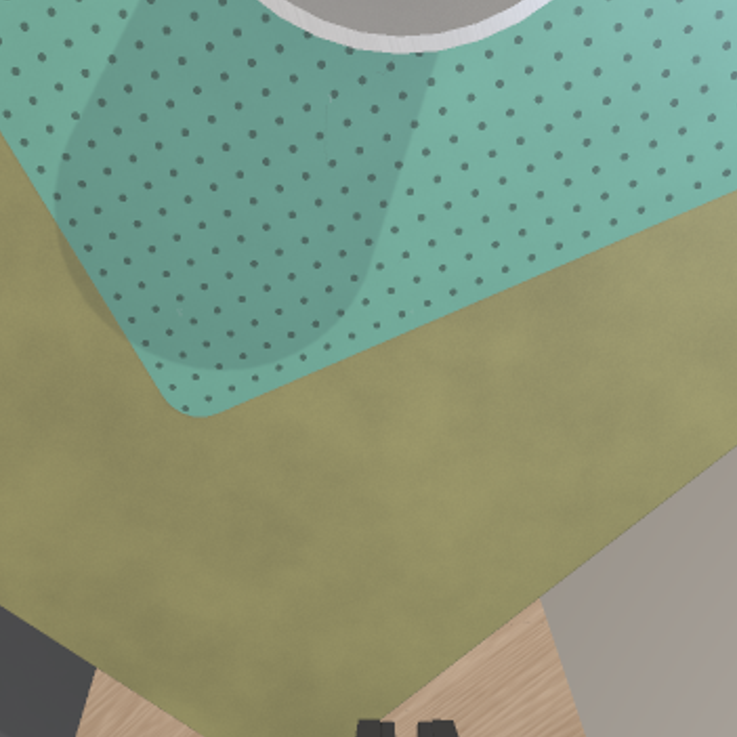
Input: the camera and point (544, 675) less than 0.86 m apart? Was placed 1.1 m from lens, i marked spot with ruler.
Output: nope
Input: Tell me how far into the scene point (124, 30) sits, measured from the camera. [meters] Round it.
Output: 0.21
